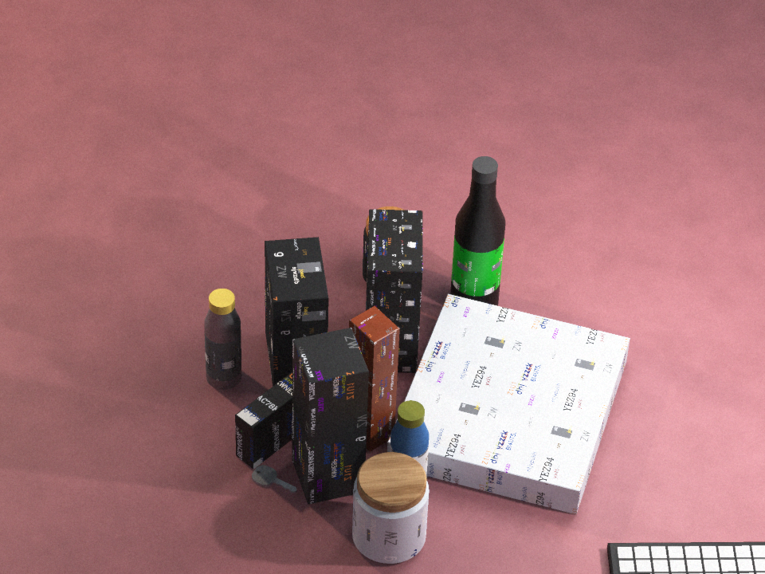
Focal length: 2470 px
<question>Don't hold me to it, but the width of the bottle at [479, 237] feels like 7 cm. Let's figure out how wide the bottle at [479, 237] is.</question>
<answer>roughly 6 cm</answer>
